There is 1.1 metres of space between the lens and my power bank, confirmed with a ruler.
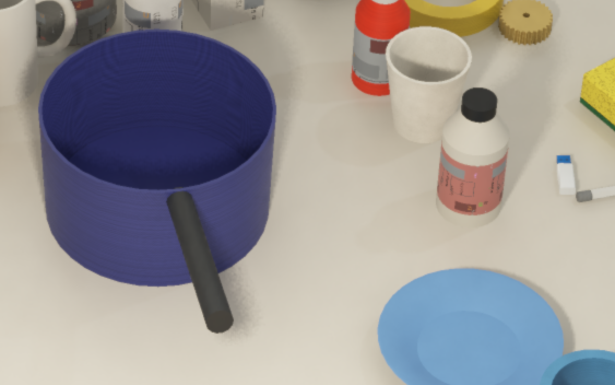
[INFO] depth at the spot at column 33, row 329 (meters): 2.4
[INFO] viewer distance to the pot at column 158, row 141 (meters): 2.5
